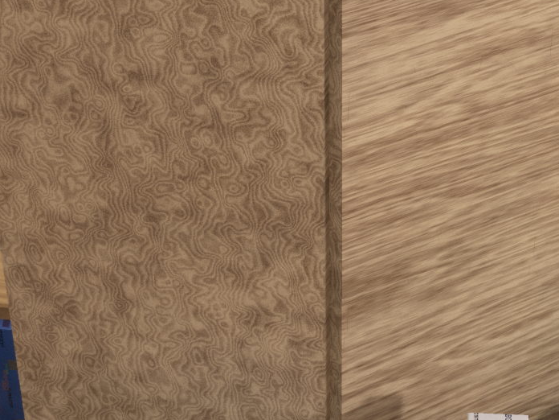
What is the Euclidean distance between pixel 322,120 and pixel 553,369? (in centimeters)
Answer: 31.8
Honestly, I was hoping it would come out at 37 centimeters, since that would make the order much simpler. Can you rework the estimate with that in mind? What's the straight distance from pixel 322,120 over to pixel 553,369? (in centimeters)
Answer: 31.8
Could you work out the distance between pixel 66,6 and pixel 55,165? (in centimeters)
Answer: 11.3
